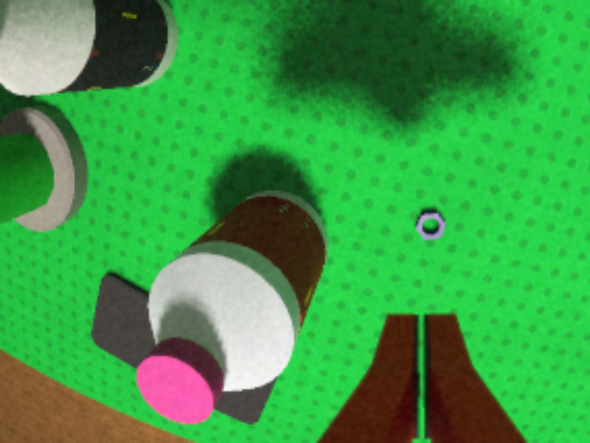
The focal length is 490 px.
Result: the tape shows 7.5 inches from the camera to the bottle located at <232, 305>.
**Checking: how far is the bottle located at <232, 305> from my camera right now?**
7.5 inches.

